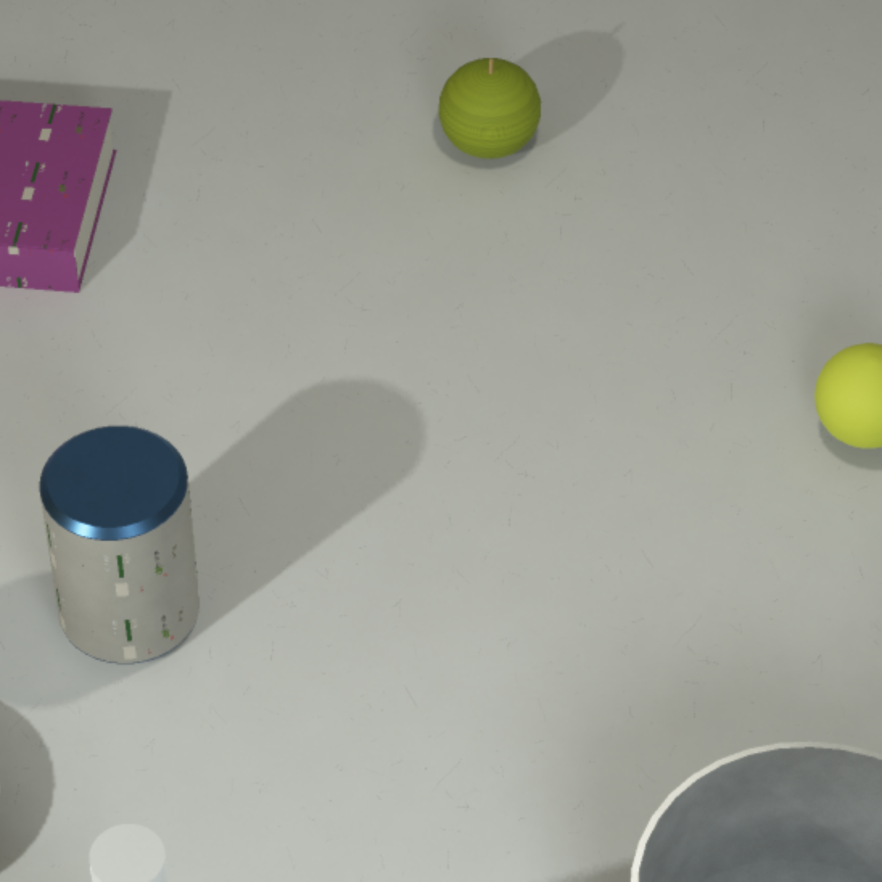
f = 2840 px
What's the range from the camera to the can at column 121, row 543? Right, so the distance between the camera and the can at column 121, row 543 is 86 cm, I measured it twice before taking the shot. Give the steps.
Depth = 86.0 cm (from the question)
So the depth is 86.0 cm.
